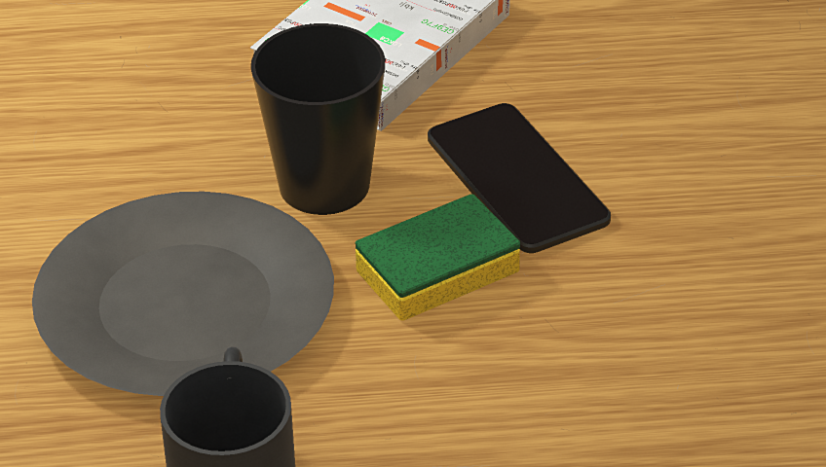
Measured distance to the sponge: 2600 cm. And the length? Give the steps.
2600 cm can't be right, so I'll go by the picture.
Depth ~ 157.1 cm
Edges: (369, 285), (504, 227)
Size in pixels = sqrt((504 - 369)**2 + (285 - 227)**2) = 147 px
Focal length ~ 2350 px
Actual size = depth * size in pixels / focal length = 157.1 * 147 / 2350 = 9.8 cm
